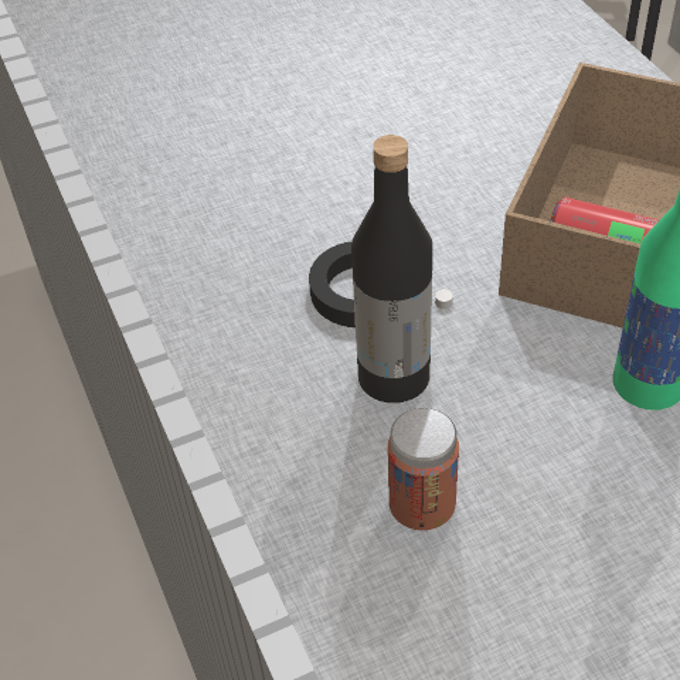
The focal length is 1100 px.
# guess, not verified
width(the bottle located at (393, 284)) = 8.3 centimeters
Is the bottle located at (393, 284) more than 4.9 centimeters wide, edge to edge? yes
